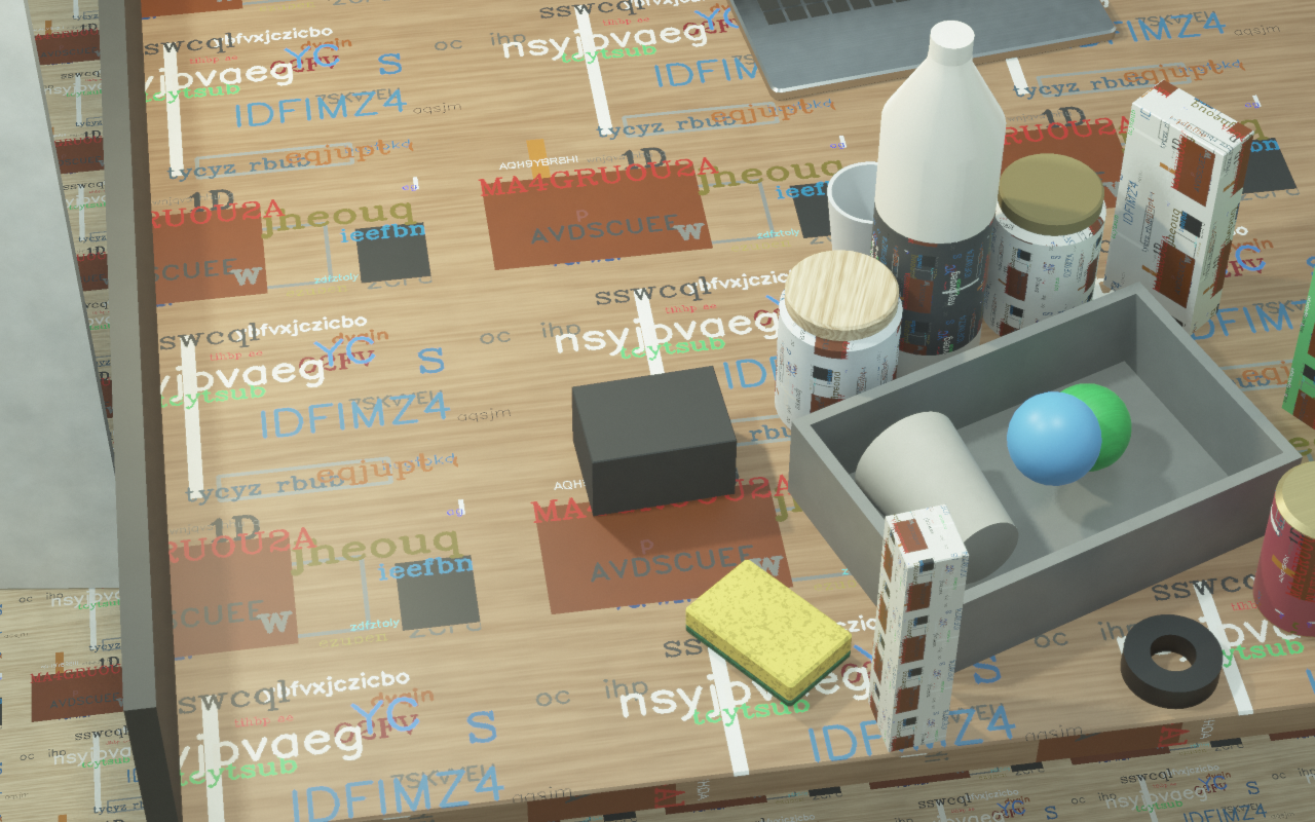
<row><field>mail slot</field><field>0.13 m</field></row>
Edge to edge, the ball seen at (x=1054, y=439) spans 0.07 m.
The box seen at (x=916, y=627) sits 1.9 m from the camera.
